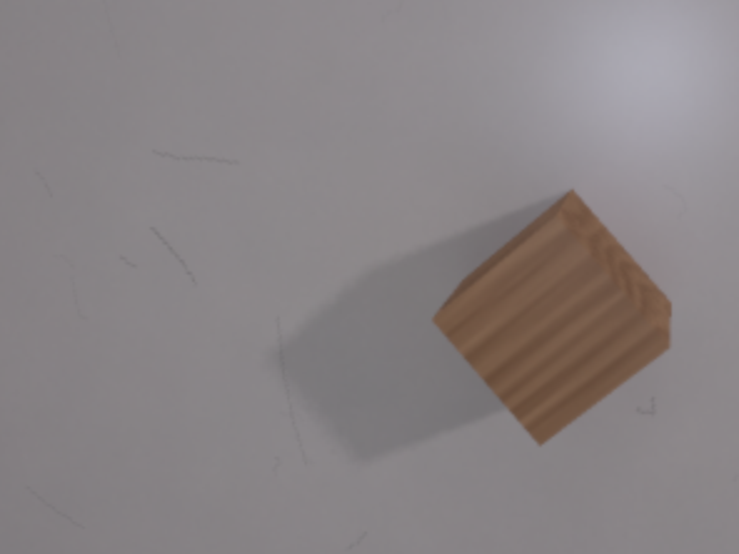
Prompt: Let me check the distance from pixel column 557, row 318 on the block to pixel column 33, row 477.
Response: 13.7 centimeters.

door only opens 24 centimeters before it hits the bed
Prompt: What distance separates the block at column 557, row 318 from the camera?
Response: 18 centimeters.

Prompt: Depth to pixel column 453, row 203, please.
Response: 21 centimeters.

